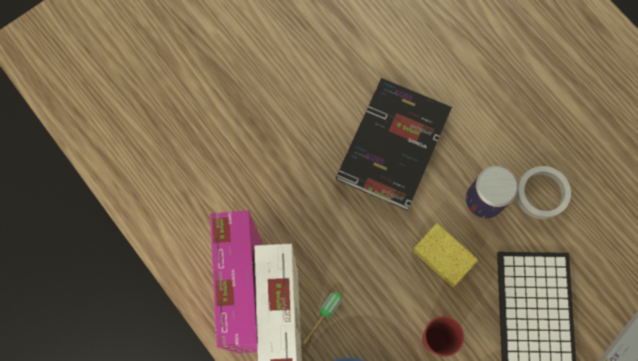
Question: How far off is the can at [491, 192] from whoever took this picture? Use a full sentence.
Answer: In camera coordinates, the can at [491, 192] has a depth of 134.5 cm.

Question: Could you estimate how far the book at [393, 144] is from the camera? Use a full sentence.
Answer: The book at [393, 144] sits 145.4 cm from the camera.

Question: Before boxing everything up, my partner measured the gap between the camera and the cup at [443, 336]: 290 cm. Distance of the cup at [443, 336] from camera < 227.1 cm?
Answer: no

